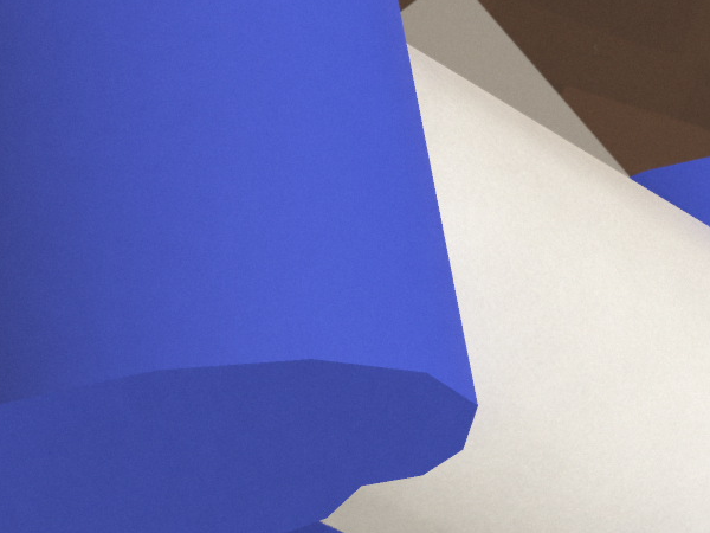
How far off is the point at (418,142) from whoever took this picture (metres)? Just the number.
0.424
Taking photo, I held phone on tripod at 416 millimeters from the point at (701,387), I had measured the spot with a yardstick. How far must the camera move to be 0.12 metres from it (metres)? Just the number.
0.296
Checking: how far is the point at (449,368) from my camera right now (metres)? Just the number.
0.37
